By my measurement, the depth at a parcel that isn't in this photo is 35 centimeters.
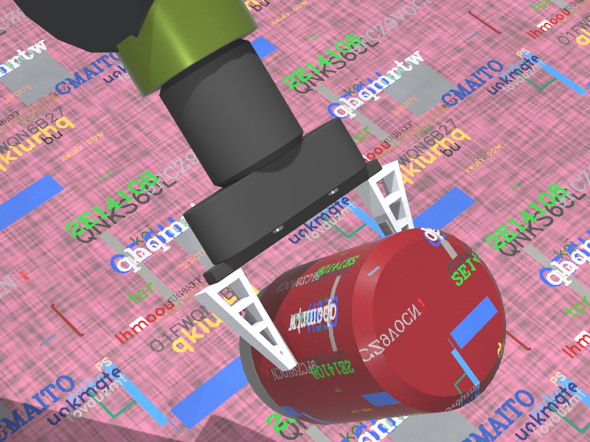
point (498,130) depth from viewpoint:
107 centimeters
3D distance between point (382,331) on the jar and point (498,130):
58 centimeters
